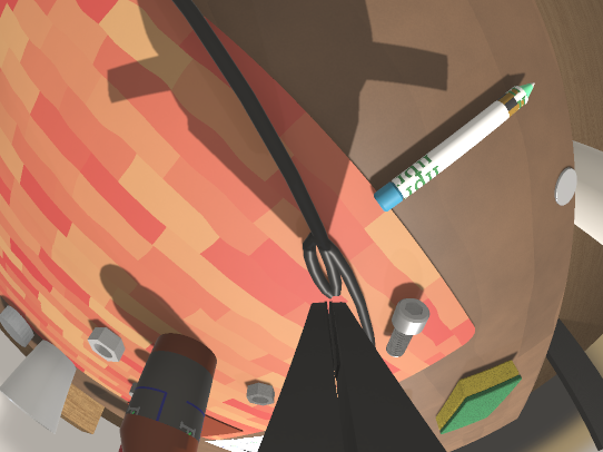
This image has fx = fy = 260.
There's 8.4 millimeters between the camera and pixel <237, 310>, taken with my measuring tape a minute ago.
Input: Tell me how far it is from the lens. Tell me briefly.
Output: It looks closer to 134 millimeters, so I'd double-check that 8.4 millimeters.
